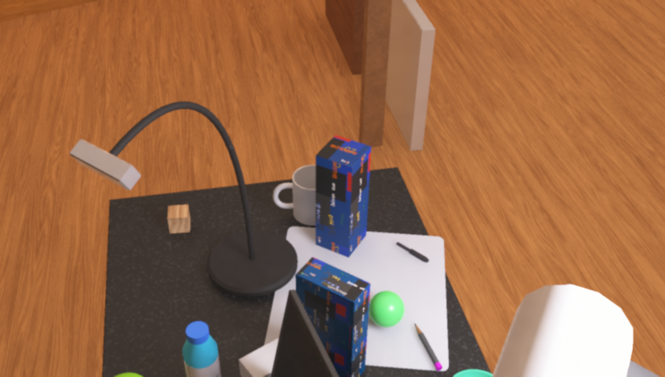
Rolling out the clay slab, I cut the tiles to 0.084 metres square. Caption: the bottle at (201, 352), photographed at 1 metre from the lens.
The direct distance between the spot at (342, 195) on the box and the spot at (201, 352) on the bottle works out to 0.354 metres.
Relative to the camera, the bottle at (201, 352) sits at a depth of 1 metre.
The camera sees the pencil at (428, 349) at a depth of 1.125 metres.
